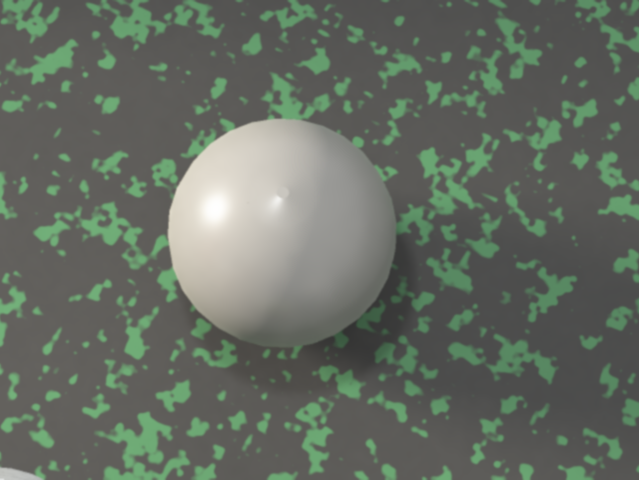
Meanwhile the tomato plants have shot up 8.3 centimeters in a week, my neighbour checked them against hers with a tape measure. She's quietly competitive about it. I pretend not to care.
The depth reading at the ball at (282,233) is 61.8 centimeters.
